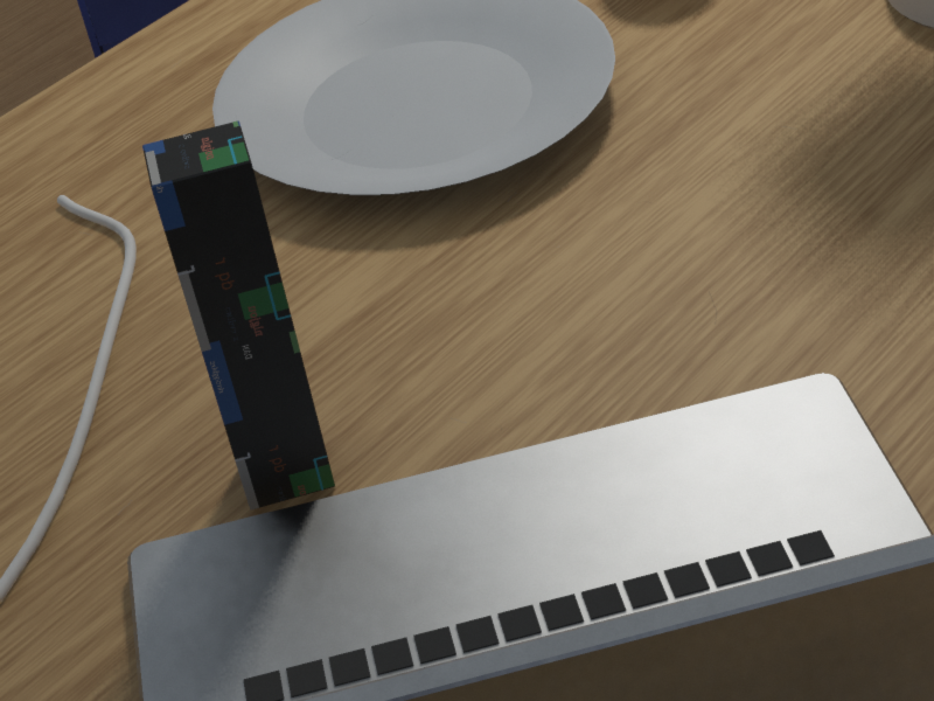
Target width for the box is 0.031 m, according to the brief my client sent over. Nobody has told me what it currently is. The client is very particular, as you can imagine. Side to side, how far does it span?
about 0.043 m
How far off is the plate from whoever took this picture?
about 1.111 m
